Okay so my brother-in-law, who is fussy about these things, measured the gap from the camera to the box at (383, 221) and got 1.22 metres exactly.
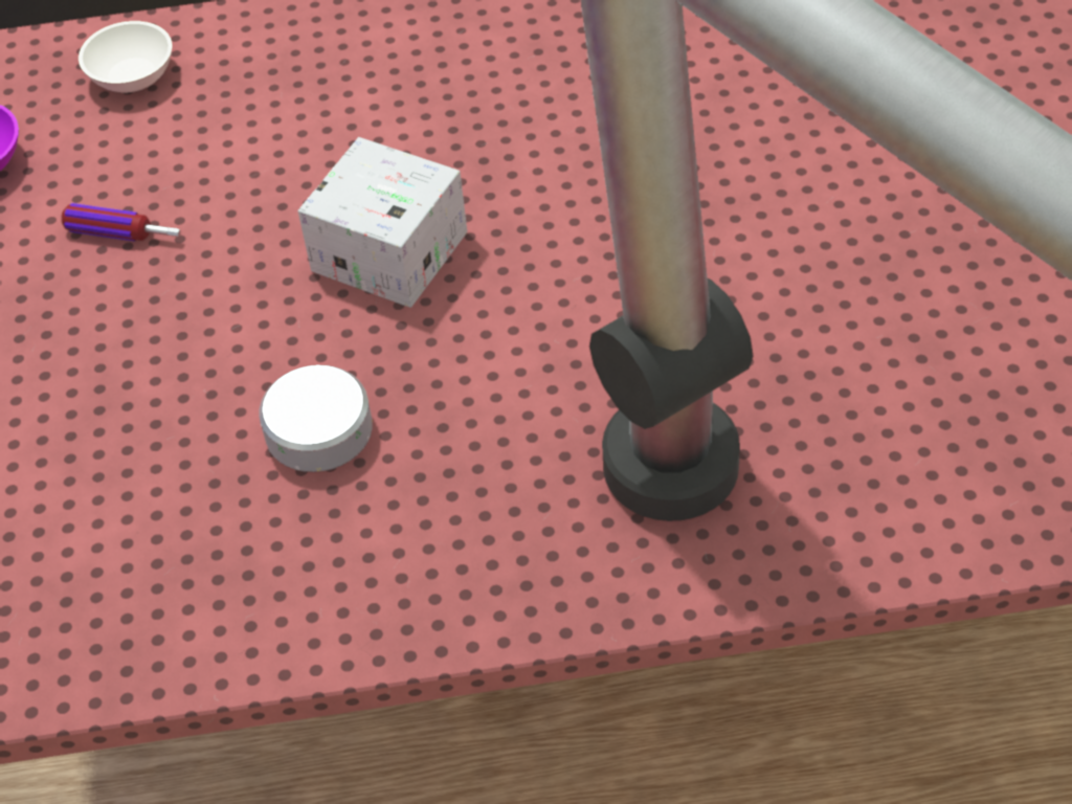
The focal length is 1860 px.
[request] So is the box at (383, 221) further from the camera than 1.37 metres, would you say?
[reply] no
